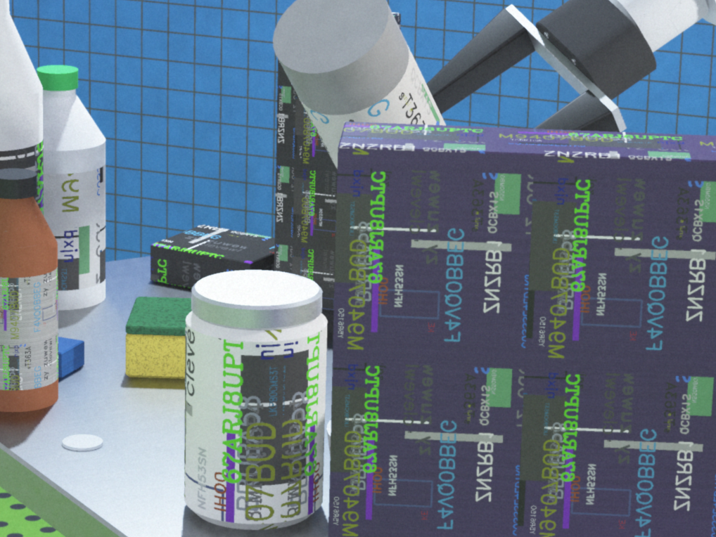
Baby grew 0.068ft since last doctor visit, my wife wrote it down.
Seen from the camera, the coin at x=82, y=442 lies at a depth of 5.4ft.
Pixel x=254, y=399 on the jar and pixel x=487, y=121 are 9.5ft apart.
